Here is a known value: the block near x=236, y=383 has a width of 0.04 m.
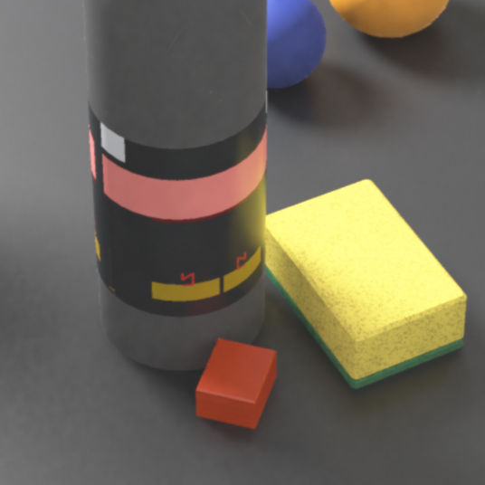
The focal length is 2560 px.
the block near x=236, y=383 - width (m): 0.04
